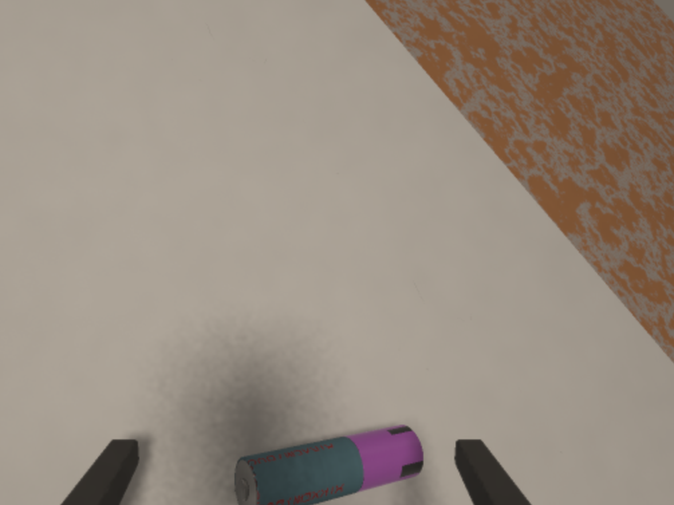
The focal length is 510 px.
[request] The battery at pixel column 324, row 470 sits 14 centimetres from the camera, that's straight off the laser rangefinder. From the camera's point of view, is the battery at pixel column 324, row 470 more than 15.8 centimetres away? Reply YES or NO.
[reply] NO.
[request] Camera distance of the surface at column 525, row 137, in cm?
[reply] 146 centimetres.
